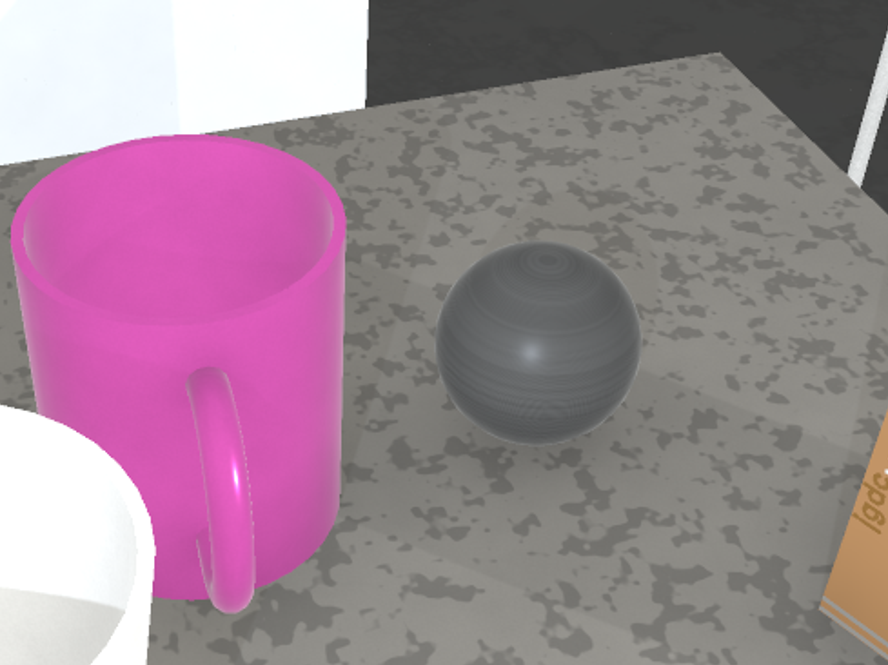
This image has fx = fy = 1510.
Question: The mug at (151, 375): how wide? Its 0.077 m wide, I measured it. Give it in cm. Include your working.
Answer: Real size = 7.7 cm, as given
So the width is 7.7 cm.
